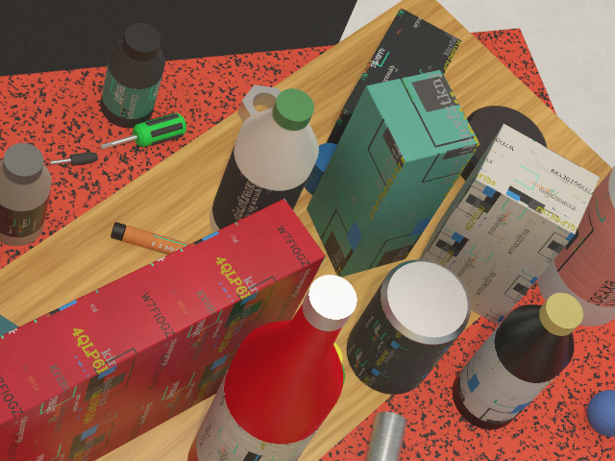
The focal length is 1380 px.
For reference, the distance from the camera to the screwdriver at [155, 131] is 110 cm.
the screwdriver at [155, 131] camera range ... 110 cm
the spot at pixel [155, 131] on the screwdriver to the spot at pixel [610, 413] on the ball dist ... 42 cm
